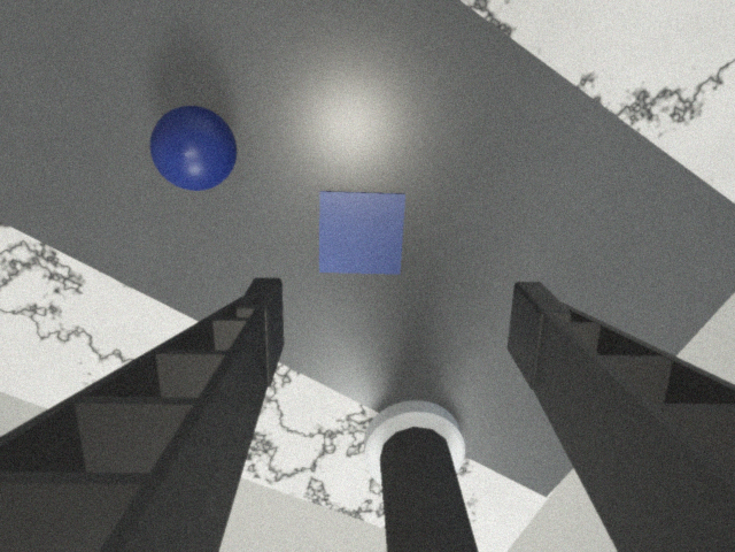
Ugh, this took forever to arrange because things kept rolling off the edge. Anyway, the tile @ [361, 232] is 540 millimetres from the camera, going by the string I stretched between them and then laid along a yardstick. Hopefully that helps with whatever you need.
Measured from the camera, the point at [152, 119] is 496 millimetres away.
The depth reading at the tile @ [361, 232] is 540 millimetres.
